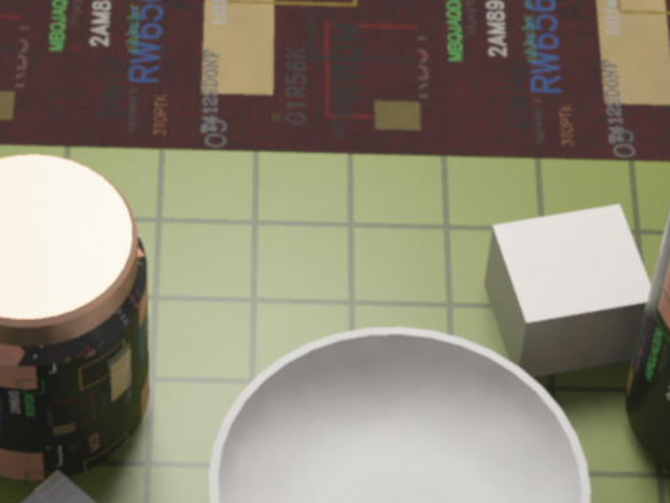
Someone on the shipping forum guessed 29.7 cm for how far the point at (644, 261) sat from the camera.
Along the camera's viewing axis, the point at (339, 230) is 100.4 cm out.
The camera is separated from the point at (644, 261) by 100.1 cm.
